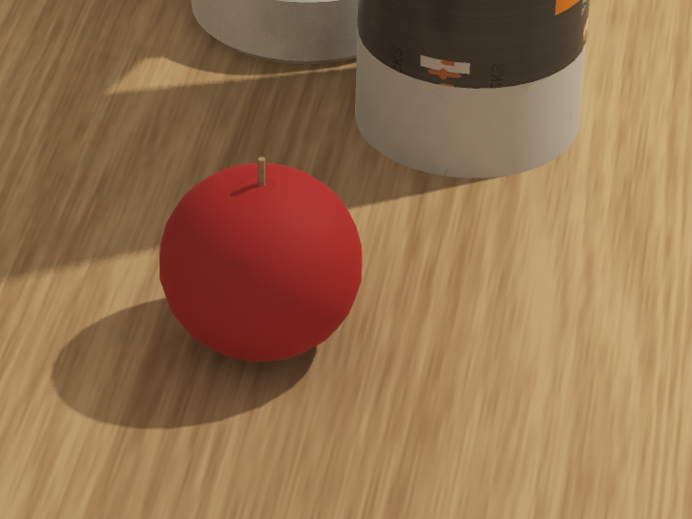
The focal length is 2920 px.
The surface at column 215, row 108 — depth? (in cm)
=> 114.6cm
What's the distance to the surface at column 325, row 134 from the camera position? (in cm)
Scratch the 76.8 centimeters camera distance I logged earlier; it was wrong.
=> 113.2cm
